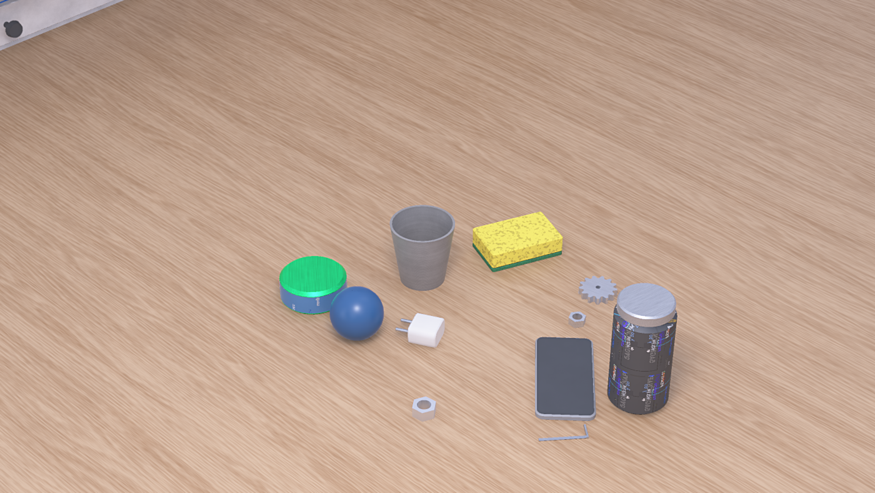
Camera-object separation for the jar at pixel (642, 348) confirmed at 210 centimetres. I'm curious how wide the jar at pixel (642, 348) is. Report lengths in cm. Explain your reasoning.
Depth ≈ 210.0 cm (from the question)
Edge pixels: (610, 345), (673, 352)
Size in the image = √((673 − 610)² + (352 − 345)²) = 63 px
Focal length ≈ 1690 px
True size = depth × size in the image / focal length = 210.0 × 63 / 1690 = 7.8 cm
